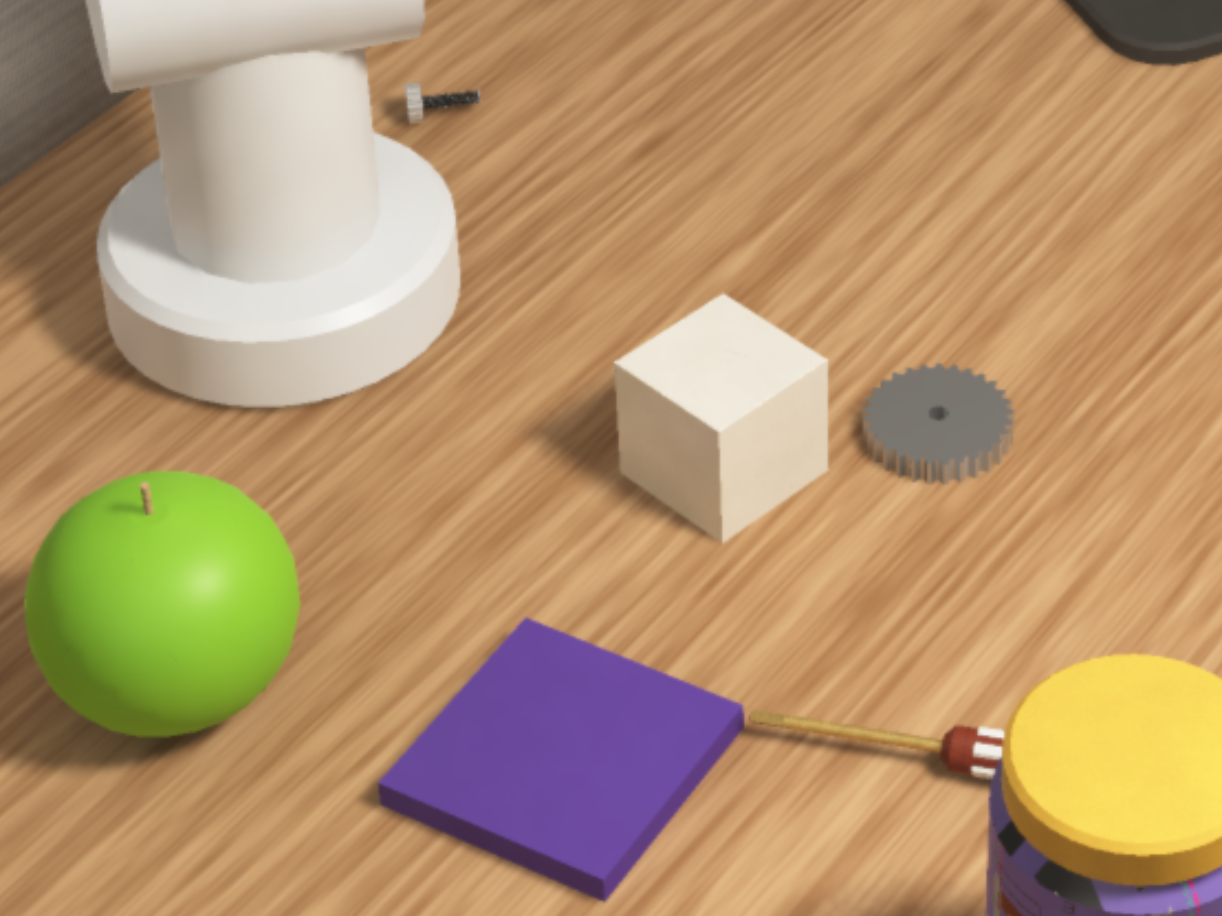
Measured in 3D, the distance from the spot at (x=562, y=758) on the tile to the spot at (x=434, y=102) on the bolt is 323 mm.
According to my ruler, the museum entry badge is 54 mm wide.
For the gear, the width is 47 mm.
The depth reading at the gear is 1160 mm.
